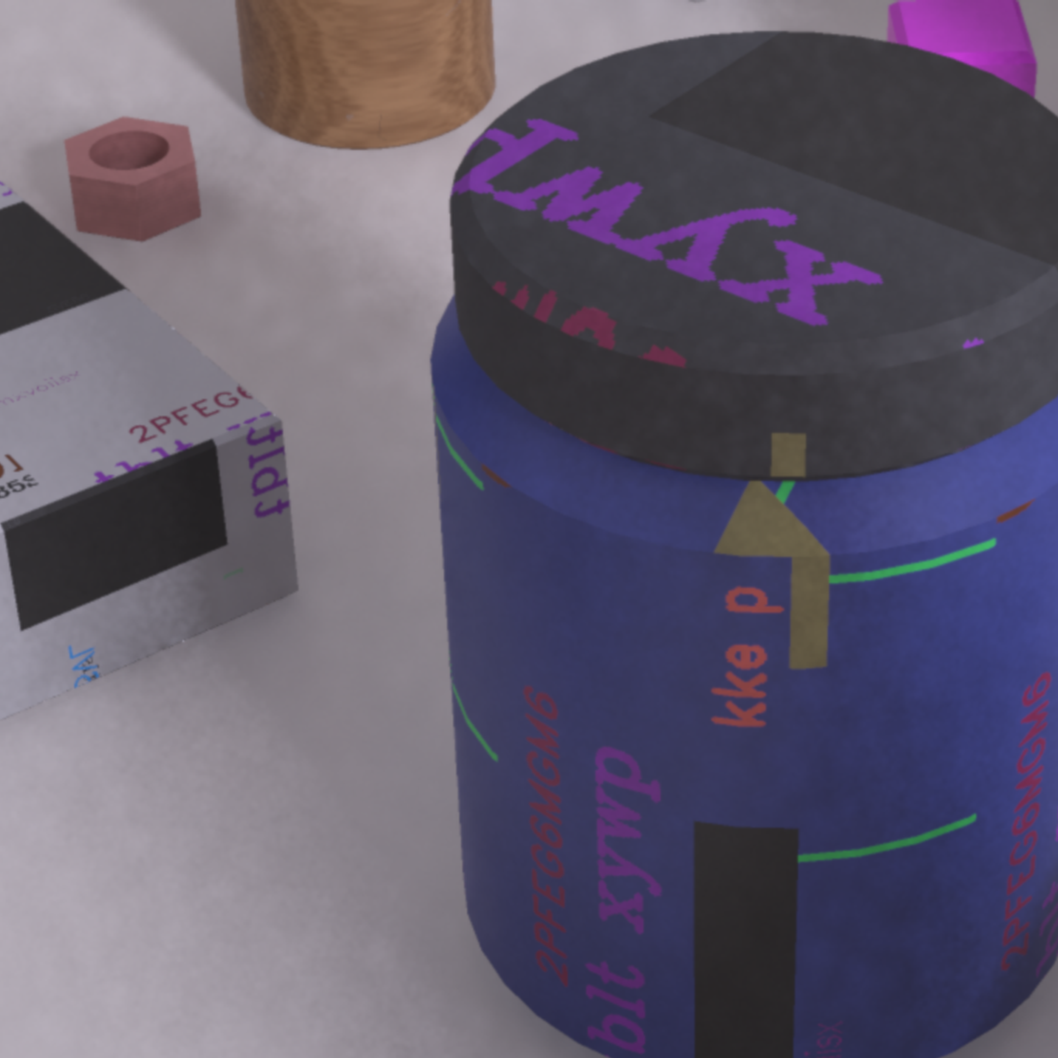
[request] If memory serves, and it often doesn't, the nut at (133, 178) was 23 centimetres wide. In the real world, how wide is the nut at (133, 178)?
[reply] About 1.9 centimetres.
